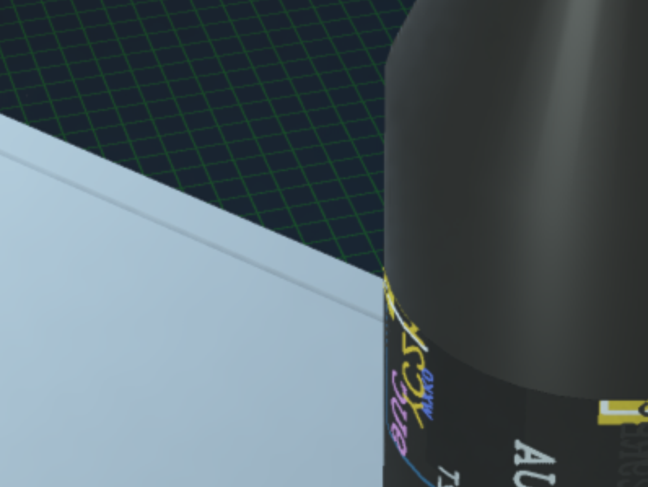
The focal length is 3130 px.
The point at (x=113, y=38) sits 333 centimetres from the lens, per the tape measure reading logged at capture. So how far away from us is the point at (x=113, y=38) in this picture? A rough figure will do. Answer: 333 centimetres.
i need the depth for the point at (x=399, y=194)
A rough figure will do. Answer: 50 centimetres.
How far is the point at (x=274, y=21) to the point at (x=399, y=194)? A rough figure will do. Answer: 286 centimetres.
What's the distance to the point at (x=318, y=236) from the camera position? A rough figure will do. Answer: 305 centimetres.
